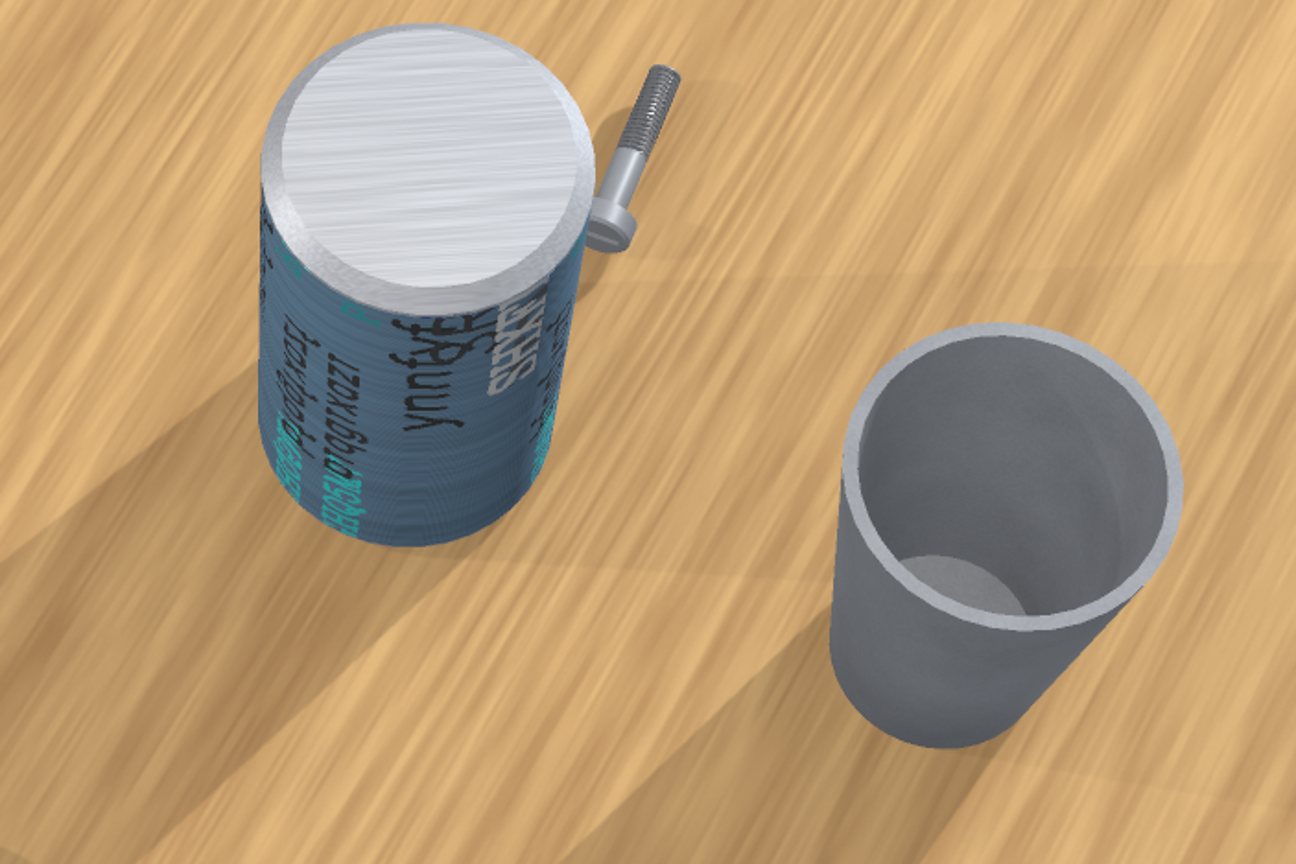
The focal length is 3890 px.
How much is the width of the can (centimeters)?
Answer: 6.3 cm
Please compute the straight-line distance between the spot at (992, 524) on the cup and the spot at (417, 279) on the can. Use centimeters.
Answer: 16.2 cm
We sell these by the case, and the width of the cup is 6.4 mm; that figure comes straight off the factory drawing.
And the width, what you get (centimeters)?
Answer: About 6.4 cm, going by the photo. Is 6.4 mm a typo?
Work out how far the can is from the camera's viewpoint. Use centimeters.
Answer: 75.2 cm
